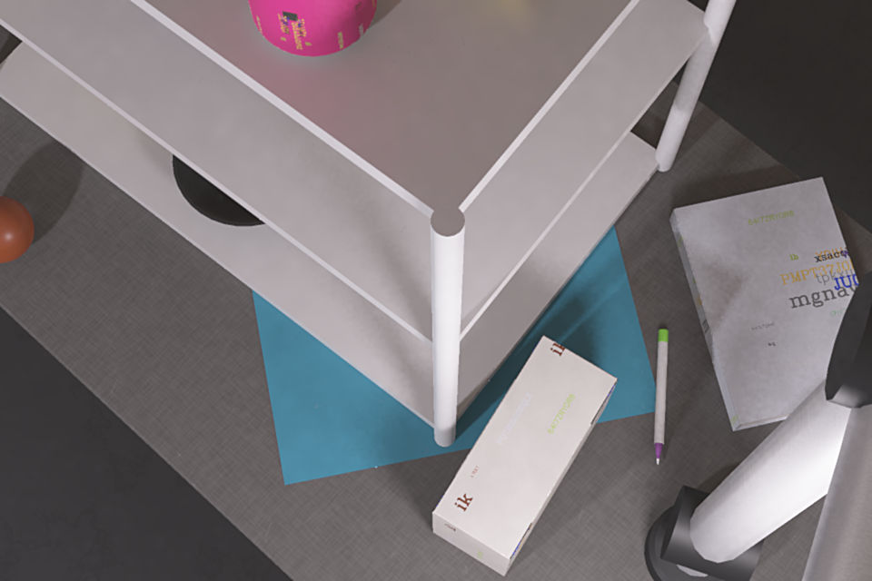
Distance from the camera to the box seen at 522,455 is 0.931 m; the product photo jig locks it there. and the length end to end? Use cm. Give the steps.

Distance from the camera ≈ 93.1 cm, as given
Edges: (464, 551), (580, 357)
Size in pixels = √((580 - 464)² + (551 - 357)²) = 226 px
Focal length ≈ 1410 px
True size = distance from the camera · size in pixels / focal length = 93.1 · 226 / 1410 = 14.9 cm
